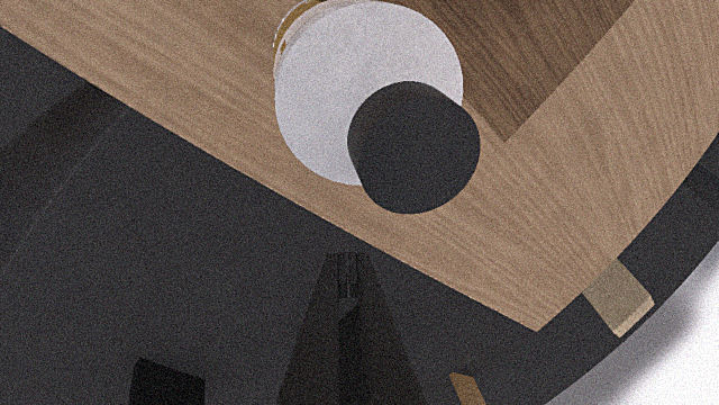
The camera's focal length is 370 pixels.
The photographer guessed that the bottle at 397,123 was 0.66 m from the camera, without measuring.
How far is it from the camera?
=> ~0.077 m
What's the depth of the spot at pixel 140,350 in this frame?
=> ~1.641 m
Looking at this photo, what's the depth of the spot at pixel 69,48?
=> ~0.158 m
